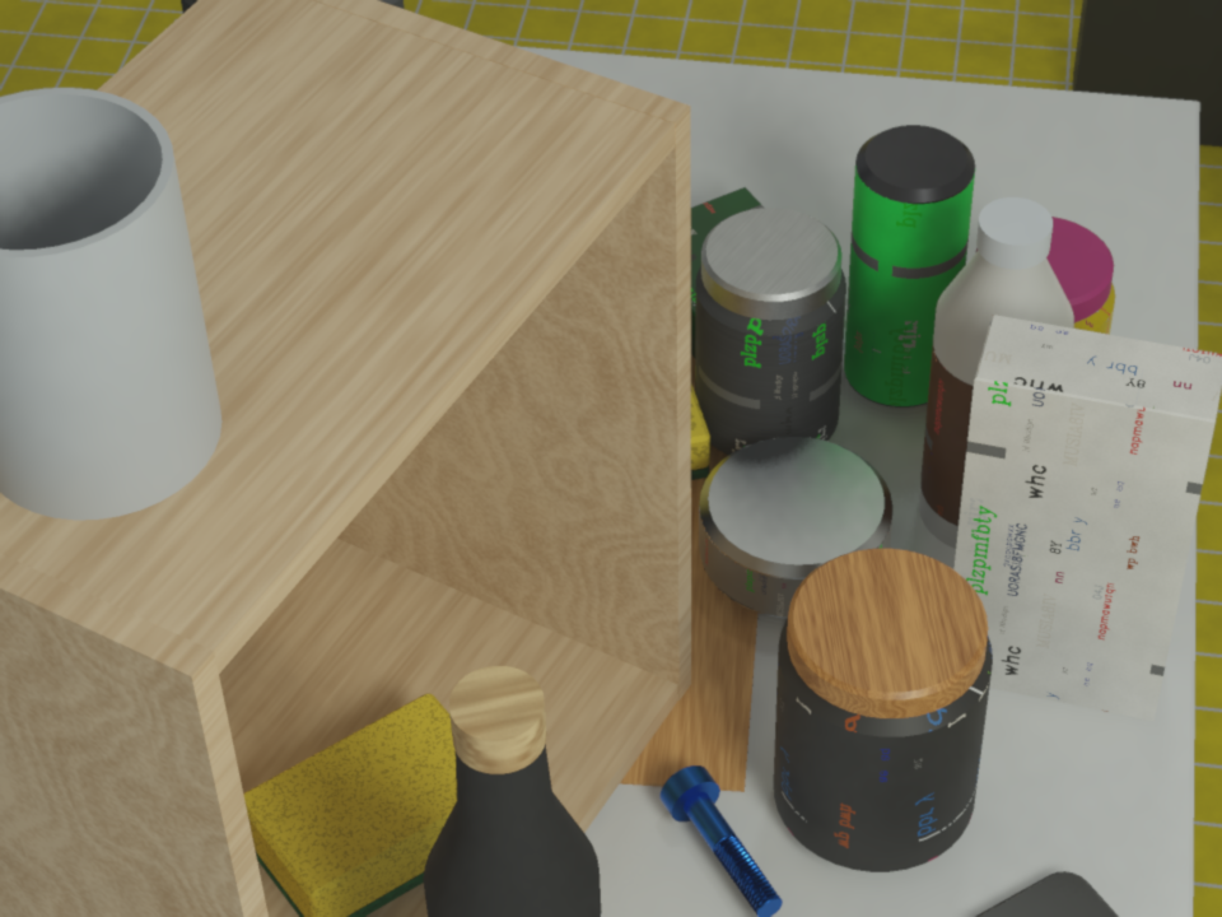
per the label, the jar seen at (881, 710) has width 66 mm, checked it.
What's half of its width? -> 33 mm
